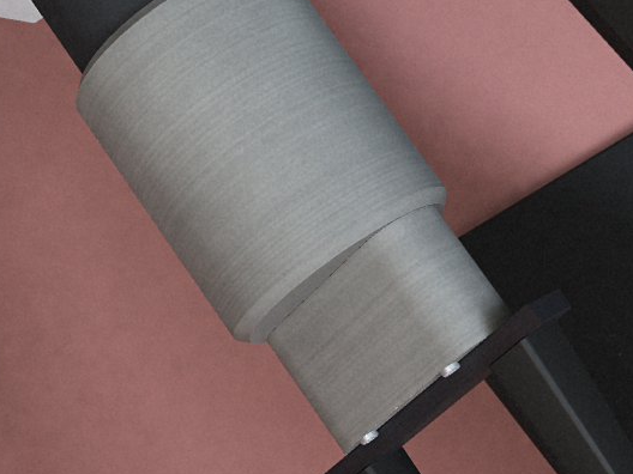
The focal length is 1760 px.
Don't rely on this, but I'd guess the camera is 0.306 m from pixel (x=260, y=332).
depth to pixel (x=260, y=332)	0.442 m
